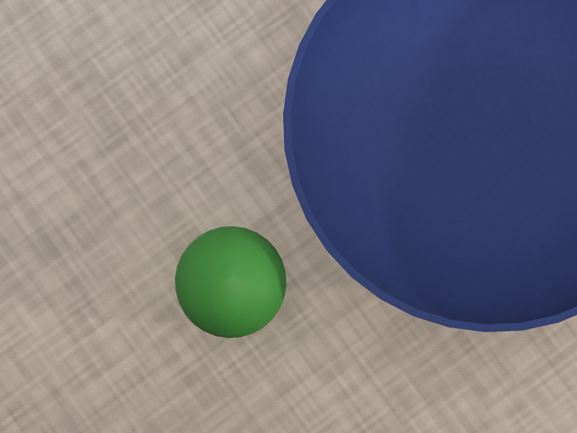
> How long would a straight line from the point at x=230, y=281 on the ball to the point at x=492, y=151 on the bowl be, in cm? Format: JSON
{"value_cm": 12.3}
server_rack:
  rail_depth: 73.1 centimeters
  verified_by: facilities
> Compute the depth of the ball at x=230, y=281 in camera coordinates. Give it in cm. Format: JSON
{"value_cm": 104.8}
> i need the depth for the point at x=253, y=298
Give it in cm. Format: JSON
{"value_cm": 105.1}
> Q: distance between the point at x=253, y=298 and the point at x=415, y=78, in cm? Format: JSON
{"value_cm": 11.7}
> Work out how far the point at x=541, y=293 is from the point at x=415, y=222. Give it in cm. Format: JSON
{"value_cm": 5.8}
